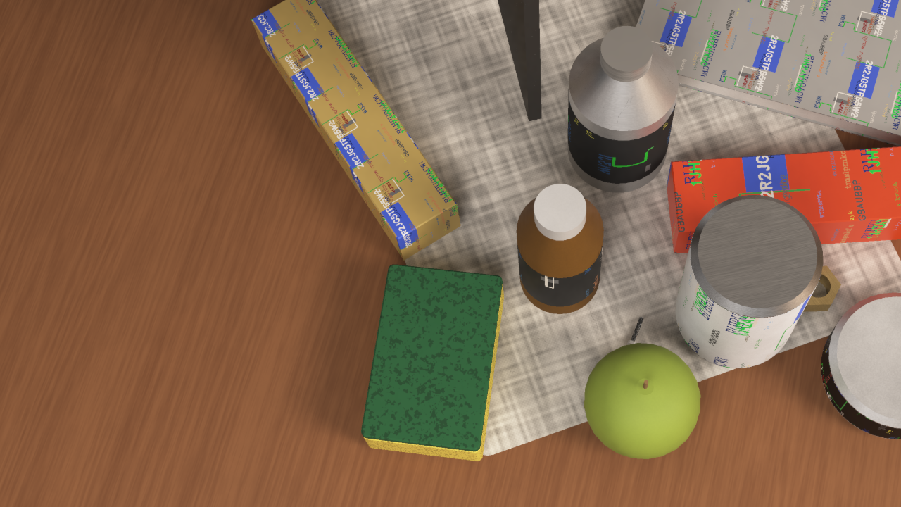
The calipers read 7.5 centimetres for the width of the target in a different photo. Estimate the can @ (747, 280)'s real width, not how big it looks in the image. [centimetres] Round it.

7 centimetres

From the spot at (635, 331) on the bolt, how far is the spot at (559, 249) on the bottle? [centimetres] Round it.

10 centimetres

